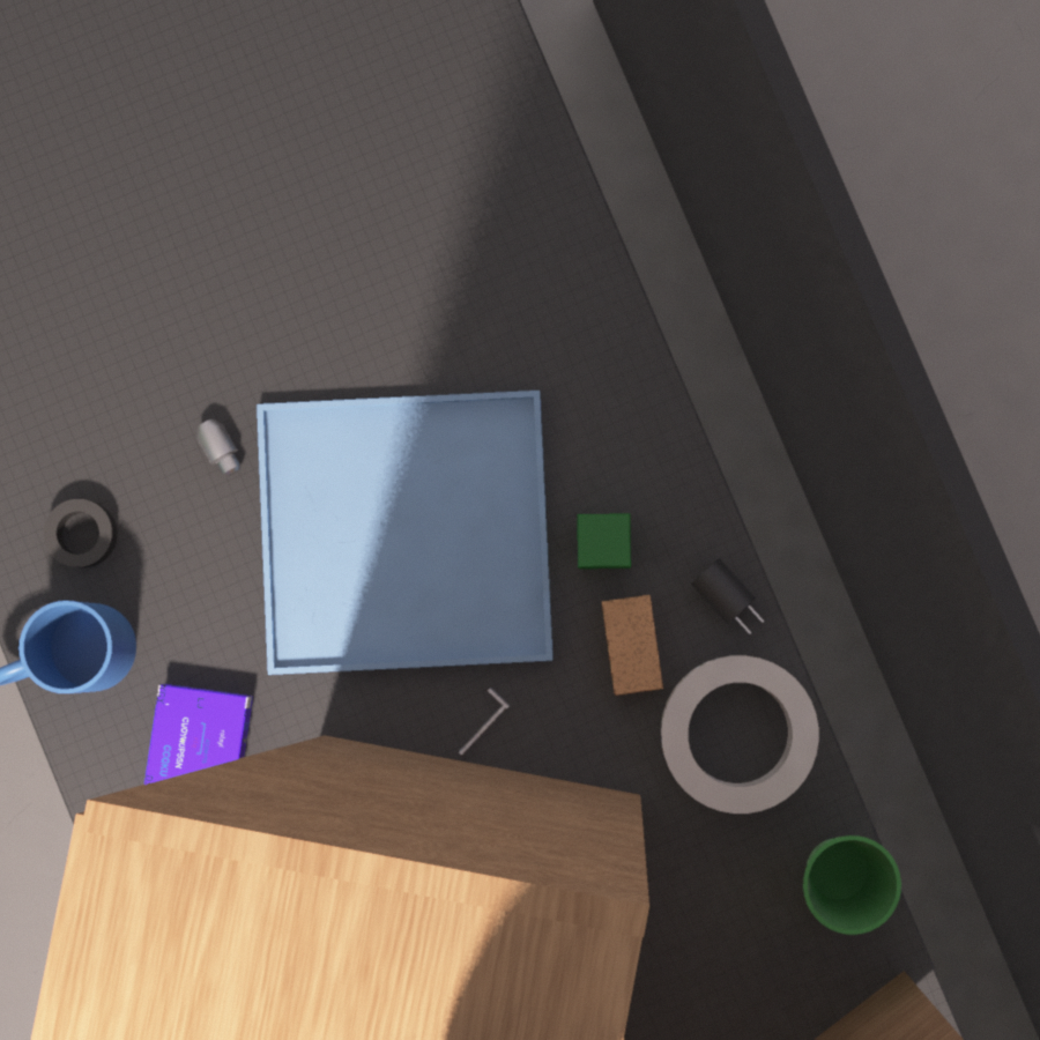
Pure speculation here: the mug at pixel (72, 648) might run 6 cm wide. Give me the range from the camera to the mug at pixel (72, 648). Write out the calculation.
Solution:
Real size ≈ 8.5 cm
Opposite edges: (19, 643), (136, 653)
Size in pixels = sqrt((136 - 19)^2 + (653 - 643)^2) = 117 px
Focal length ≈ 2300 px
Depth = focal length * real size / size in pixels = 2300 * 8.5 / 117 = 167.1 cm
